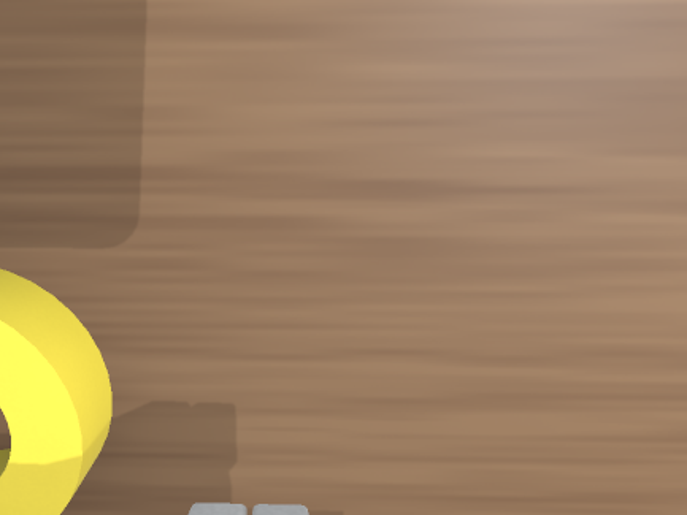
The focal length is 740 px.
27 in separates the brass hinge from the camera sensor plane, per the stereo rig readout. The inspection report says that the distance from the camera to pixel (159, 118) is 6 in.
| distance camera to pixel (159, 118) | 6 in |
